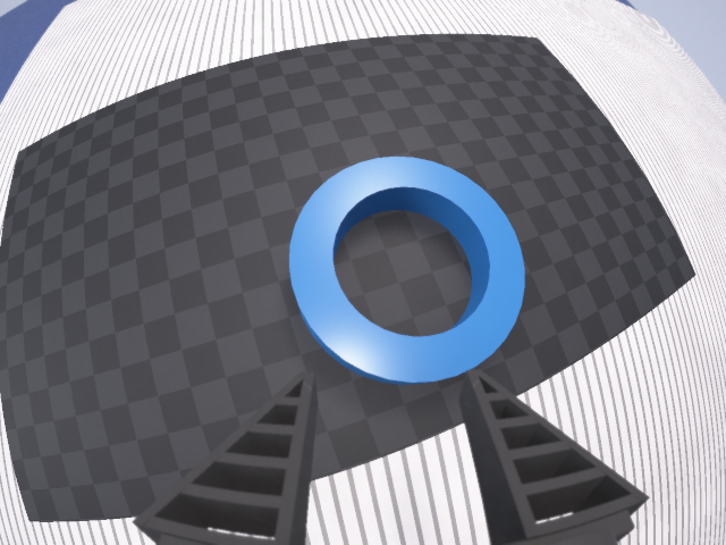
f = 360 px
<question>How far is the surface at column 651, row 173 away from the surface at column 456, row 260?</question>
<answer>9.4 inches</answer>
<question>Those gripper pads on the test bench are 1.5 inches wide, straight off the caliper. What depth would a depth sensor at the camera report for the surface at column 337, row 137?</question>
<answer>8.4 inches</answer>
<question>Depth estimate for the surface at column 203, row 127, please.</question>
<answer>8.2 inches</answer>
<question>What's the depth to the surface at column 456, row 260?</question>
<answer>7.5 inches</answer>
